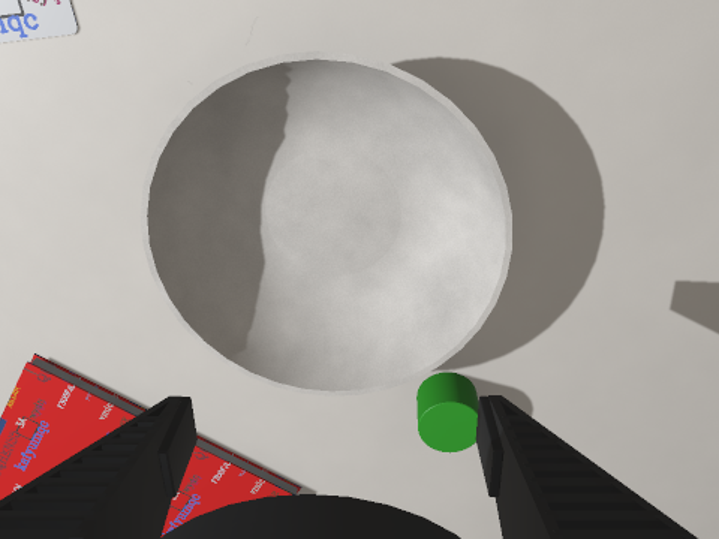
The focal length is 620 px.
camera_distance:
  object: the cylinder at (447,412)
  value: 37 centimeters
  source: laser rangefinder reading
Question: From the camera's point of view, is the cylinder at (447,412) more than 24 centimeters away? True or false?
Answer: True.

